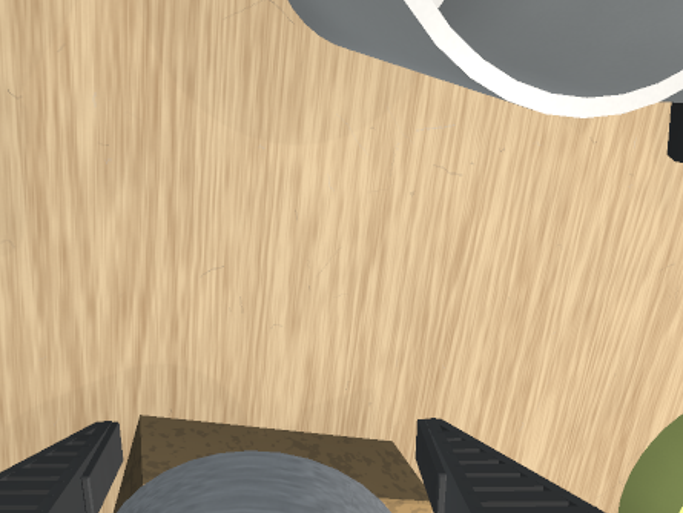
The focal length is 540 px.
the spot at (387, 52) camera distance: 103 millimetres
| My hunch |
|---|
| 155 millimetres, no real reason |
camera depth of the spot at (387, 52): 103 millimetres
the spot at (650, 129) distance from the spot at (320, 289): 133 millimetres
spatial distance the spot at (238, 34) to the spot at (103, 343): 96 millimetres
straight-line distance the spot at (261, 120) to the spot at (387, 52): 58 millimetres
